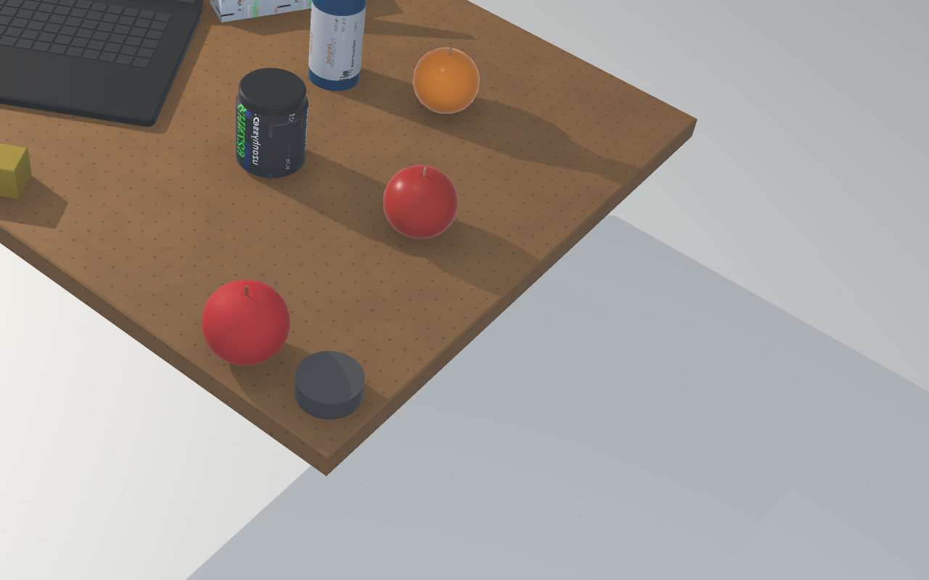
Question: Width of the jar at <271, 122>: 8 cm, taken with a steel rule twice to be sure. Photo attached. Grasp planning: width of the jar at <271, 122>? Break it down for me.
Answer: Real span = 8.0 cm (as stated)
There's nothing to calculate: the width is 8.0 cm.
